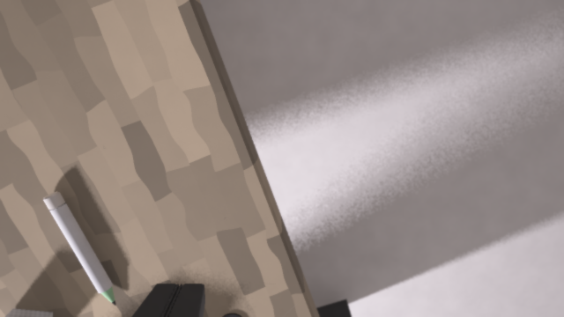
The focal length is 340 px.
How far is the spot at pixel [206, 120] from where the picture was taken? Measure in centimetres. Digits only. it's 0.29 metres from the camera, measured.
29

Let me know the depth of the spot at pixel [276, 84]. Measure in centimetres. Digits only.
109.4

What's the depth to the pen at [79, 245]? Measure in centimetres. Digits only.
30.8

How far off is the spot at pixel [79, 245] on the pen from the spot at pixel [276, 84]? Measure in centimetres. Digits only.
86.4

